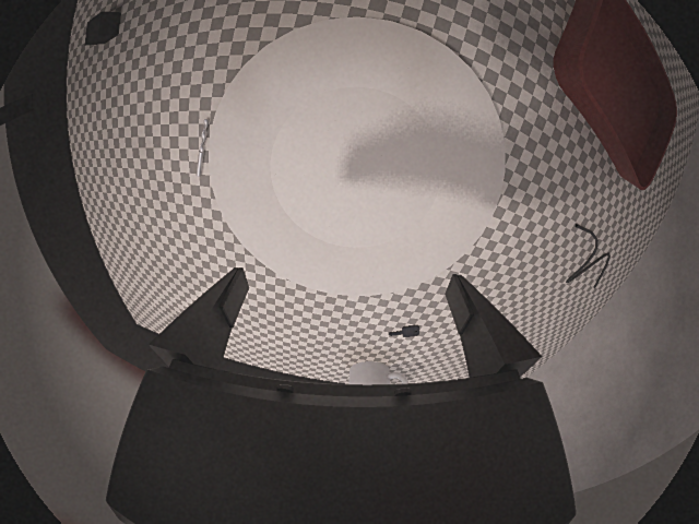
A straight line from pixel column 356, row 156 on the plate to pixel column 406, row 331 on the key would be 0.236 m long.
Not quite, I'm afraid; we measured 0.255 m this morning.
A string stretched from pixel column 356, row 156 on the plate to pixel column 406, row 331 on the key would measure 0.255 m.
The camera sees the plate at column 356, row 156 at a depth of 0.193 m.
